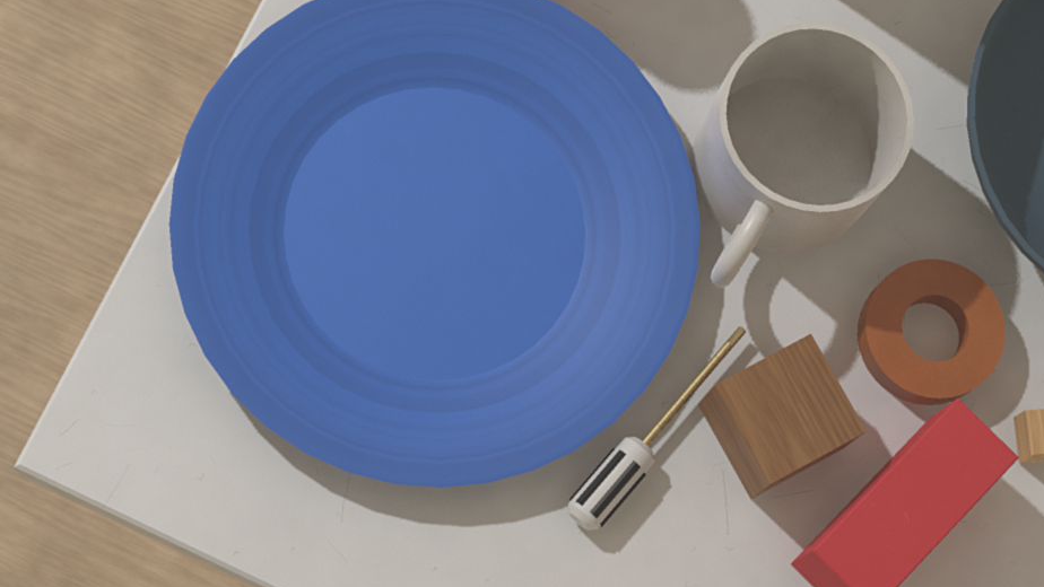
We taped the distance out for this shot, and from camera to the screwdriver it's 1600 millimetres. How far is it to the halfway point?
800 millimetres
